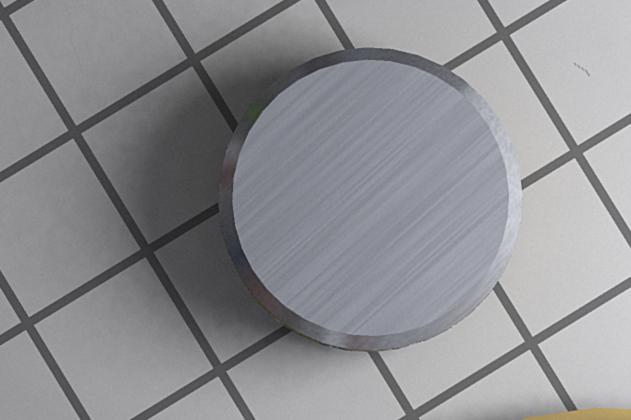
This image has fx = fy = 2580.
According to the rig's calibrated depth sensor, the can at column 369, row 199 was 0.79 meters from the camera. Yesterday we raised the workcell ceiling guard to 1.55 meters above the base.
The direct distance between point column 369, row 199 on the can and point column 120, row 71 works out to 0.1 meters.
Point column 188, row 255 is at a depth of 0.83 meters.
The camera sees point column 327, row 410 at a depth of 0.82 meters.
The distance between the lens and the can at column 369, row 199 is 0.79 meters.
